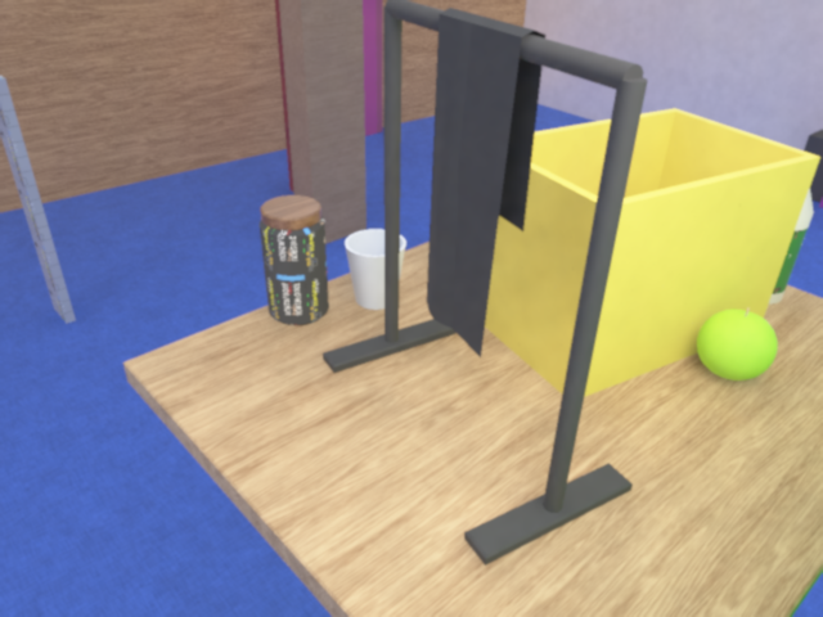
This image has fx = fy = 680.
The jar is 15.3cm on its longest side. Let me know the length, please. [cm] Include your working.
True size = 15.3 cm (your figure)
No estimate is needed, so the answer is 15.3 cm.
